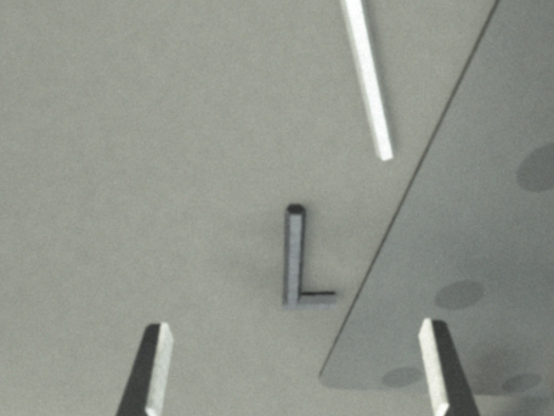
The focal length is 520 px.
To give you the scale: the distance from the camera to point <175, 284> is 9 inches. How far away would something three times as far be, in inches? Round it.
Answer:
27
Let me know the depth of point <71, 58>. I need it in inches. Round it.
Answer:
6
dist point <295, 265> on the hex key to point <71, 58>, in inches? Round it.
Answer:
4
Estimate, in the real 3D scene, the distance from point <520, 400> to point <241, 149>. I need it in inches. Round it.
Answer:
10
